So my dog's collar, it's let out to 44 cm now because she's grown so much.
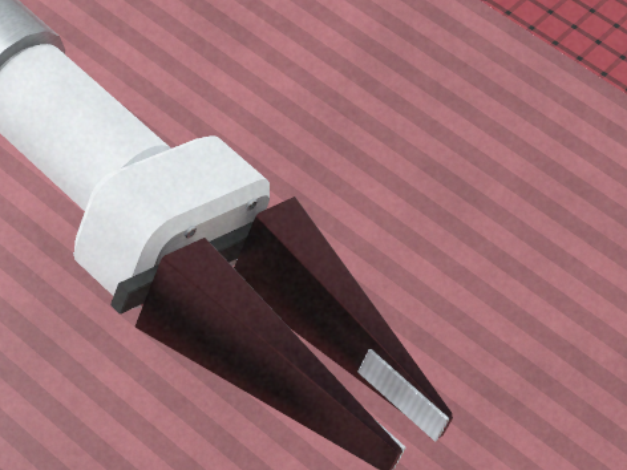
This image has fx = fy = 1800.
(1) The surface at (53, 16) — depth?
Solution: ~113.3 cm
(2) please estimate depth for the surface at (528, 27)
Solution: ~238.1 cm
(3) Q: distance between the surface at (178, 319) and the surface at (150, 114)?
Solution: ~45.6 cm
